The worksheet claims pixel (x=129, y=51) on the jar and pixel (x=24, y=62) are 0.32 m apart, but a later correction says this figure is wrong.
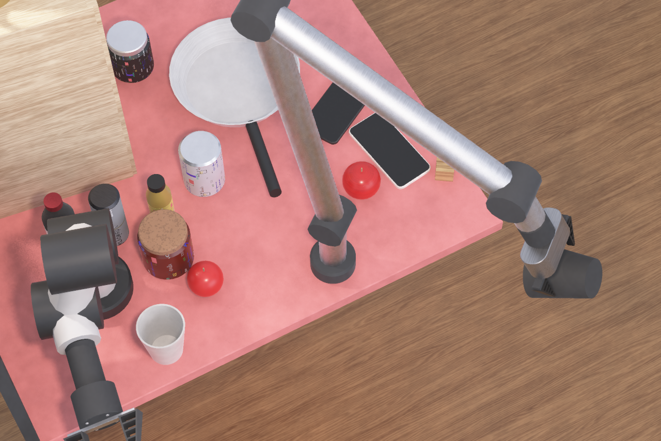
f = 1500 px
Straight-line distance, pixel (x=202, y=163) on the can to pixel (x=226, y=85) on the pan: 0.26 m.
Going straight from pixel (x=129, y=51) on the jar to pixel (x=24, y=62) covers 0.42 m.
